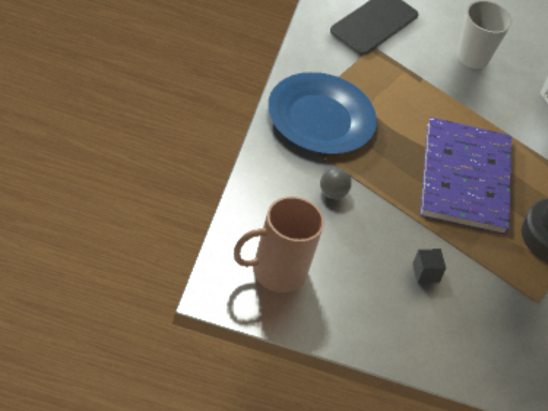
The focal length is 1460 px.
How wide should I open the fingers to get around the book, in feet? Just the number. 0.4
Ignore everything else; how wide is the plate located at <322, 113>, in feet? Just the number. 0.5
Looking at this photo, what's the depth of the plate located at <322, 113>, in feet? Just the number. 6.8
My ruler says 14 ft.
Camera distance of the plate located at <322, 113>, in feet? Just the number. 14
